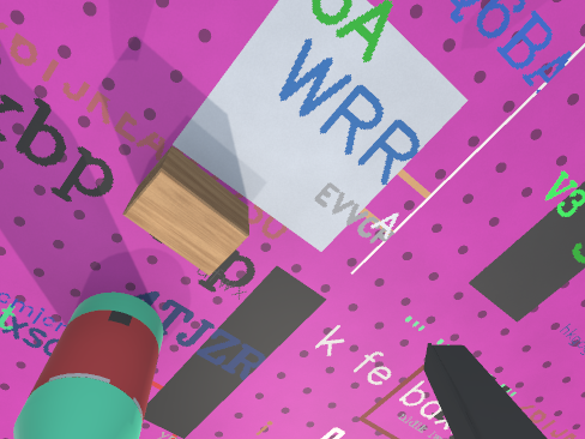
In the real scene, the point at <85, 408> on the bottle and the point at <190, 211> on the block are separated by 8.4cm, point to point.
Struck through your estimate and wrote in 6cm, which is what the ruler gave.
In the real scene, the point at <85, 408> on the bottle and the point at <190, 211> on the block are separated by 6cm, point to point.
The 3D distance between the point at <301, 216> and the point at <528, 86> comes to 8.1cm.
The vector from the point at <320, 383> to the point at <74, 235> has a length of 11.3cm.
